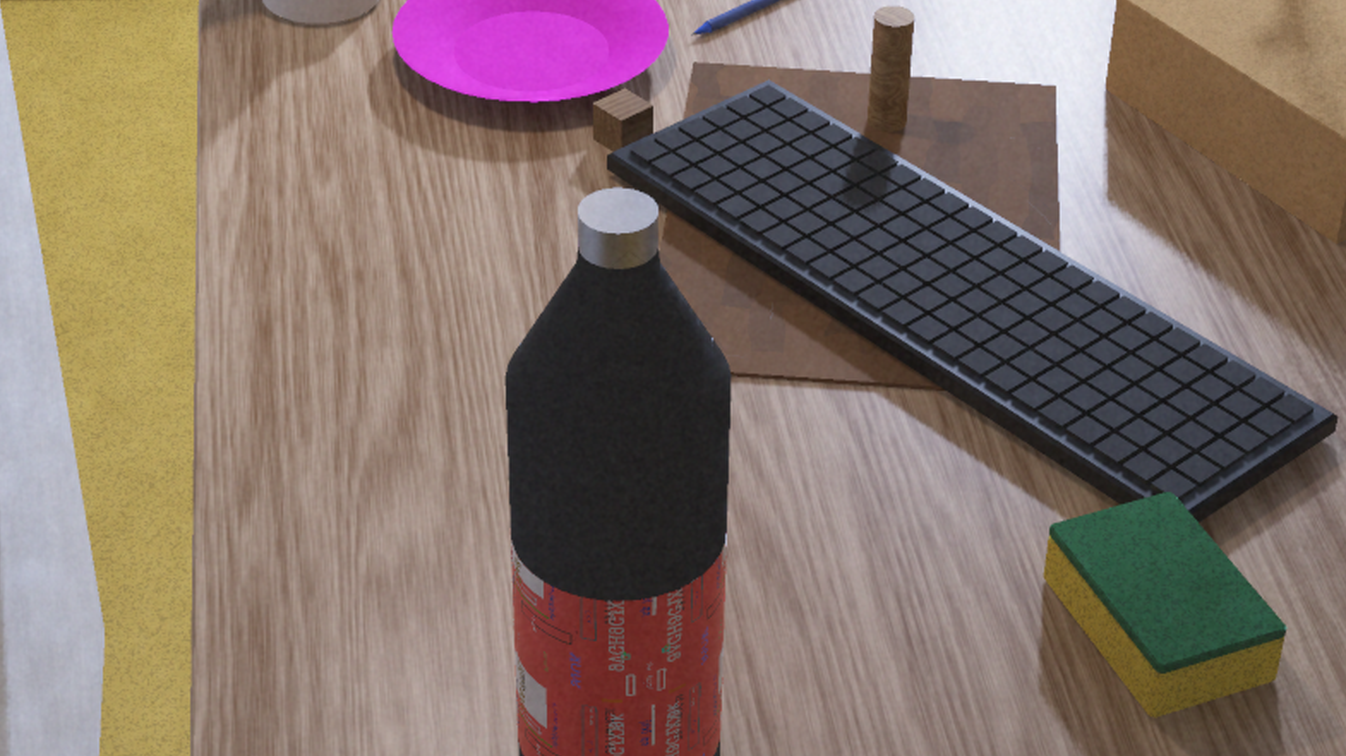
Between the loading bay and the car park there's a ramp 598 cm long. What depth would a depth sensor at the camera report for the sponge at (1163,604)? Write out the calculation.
Real size ≈ 11.1 cm
Opposite edges: (1096, 512), (1233, 692)
Size in pixels = √((1233 − 1096)² + (692 − 512)²) = 226 px
Focal length ≈ 2640 px
Depth = focal length × real size ÷ size in pixels = 2640 × 11.1 ÷ 226 = 129.7 cm
